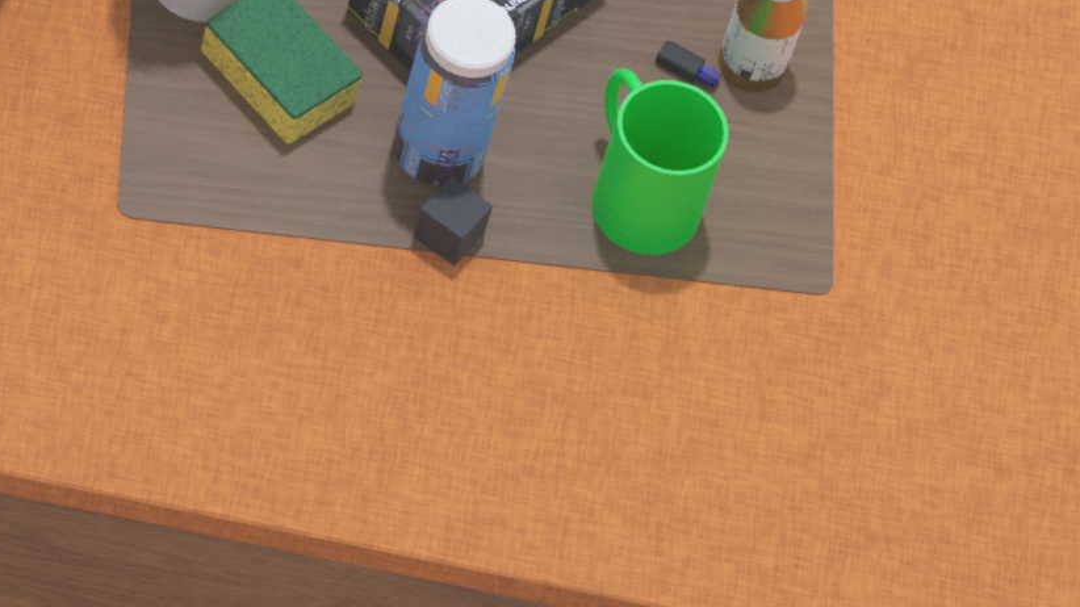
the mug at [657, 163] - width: 0.08 meters.
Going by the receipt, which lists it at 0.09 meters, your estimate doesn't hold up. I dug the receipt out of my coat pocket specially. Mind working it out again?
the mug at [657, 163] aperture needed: 0.09 meters.
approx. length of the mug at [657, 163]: 0.15 meters.
